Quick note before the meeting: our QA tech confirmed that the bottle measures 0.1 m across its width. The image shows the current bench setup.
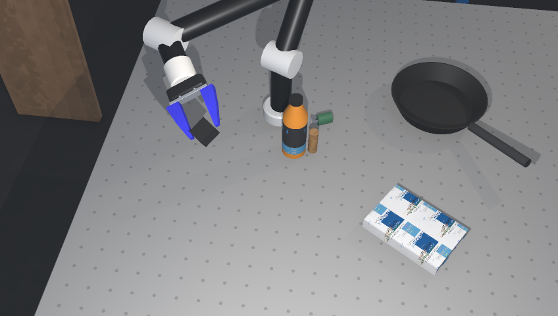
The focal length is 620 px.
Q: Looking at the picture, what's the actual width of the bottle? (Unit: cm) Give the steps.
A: True size = 10.0 cm (your figure)
So the width is 10.0 cm.
